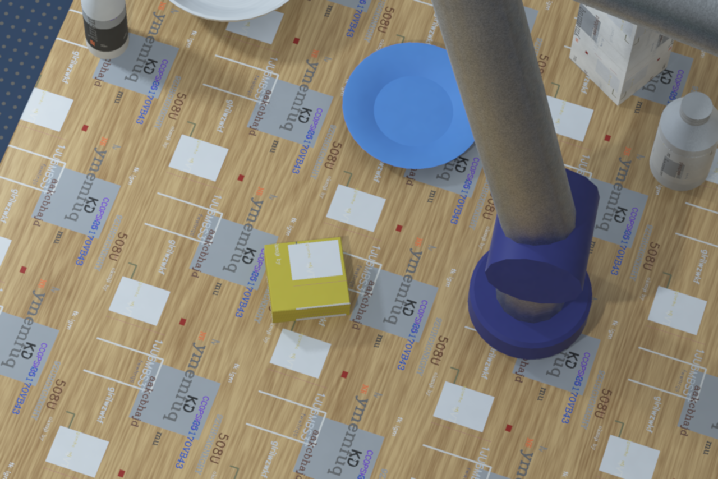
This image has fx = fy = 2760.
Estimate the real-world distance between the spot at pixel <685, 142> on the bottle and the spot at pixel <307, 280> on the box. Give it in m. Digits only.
0.38

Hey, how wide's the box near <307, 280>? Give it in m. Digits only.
0.07

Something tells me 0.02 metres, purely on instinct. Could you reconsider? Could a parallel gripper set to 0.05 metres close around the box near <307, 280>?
no

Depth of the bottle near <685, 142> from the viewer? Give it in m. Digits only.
2.63

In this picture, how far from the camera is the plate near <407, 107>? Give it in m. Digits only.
2.73

